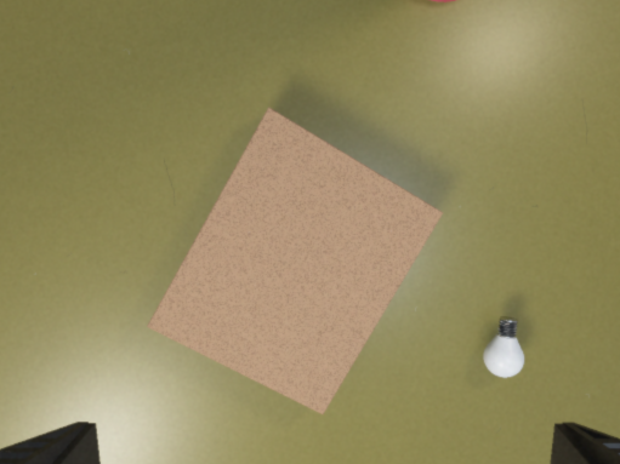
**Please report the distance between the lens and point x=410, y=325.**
0.444 m

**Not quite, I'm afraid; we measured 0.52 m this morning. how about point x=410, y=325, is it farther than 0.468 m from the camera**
yes

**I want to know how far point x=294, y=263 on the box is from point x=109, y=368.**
0.232 m

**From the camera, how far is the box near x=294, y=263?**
0.459 m

